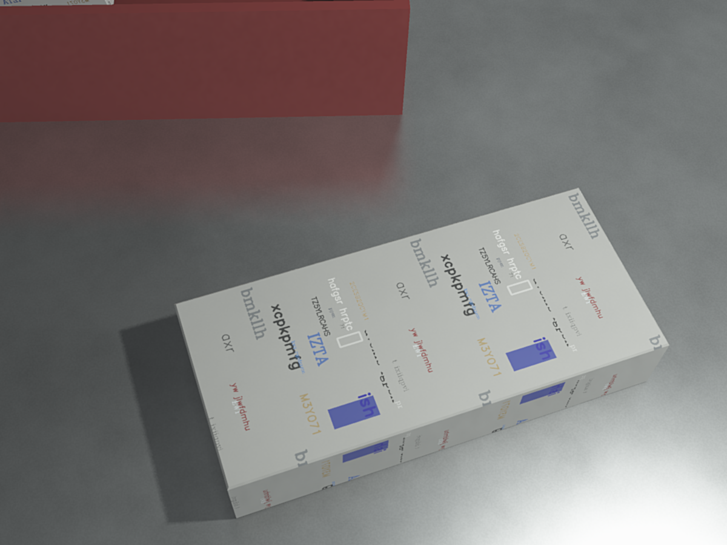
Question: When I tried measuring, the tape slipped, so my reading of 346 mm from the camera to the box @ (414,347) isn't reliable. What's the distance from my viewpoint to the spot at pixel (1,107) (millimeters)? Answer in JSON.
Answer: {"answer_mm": 497}

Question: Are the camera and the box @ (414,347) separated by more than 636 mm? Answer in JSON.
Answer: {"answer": false}

